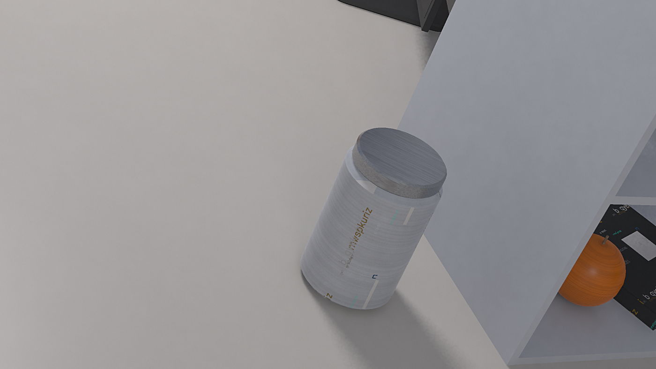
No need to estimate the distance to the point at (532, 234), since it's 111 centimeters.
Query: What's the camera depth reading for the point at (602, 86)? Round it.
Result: 104 centimeters
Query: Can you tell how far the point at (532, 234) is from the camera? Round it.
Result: 111 centimeters
